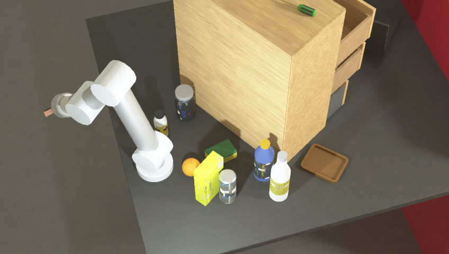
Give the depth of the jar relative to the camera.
8.2 ft
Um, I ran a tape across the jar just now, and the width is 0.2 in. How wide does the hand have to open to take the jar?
It looks closer to 0.2 ft, so I'd double-check that 0.2 in.
